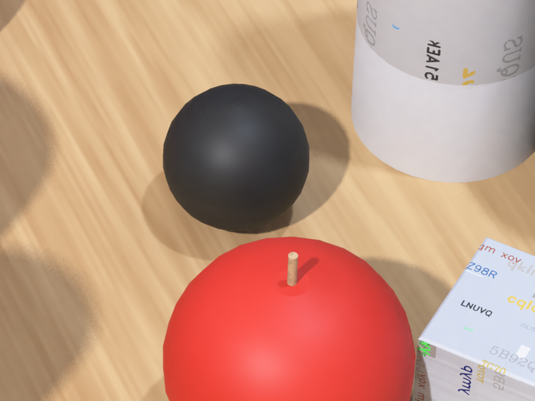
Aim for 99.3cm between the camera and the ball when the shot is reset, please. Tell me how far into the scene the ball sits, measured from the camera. I'd say 77.3cm.
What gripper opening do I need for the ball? Somewhere near 4.2cm.
